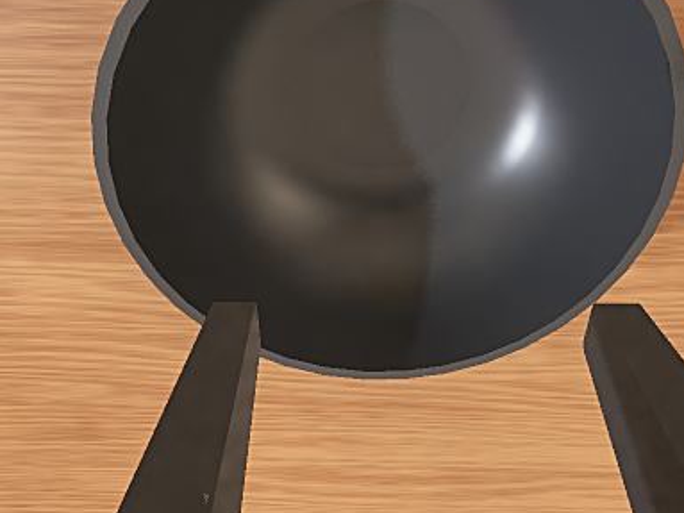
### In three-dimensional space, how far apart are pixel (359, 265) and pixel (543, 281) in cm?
5

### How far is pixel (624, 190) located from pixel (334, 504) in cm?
19.5

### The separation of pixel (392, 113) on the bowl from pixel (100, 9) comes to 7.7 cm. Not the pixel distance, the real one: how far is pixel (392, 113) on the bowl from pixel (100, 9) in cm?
7.7

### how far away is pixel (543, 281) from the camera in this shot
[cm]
17.9

